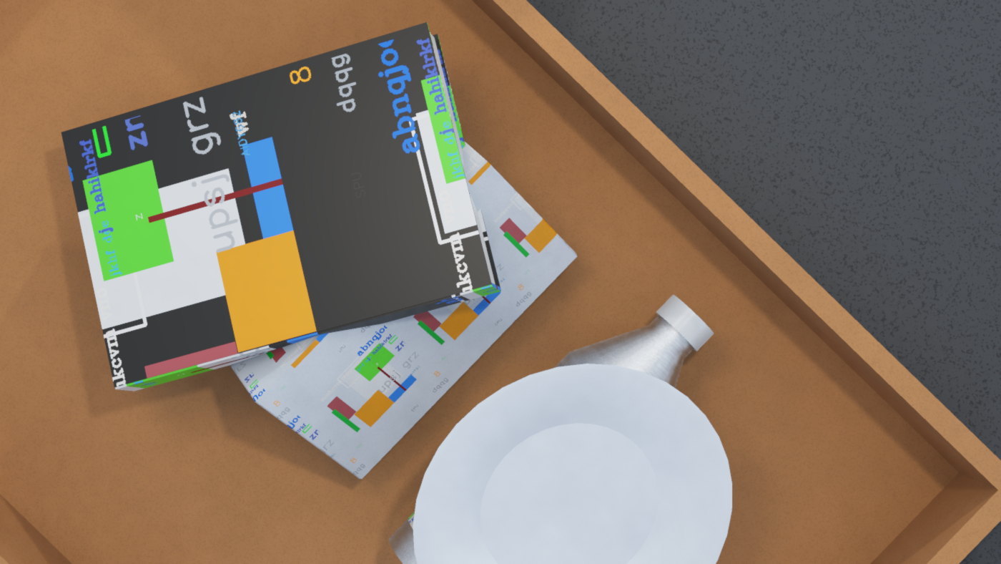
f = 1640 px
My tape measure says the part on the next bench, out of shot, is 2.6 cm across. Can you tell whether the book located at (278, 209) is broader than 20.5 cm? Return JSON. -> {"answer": false}
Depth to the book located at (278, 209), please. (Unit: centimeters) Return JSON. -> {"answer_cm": 82.6}
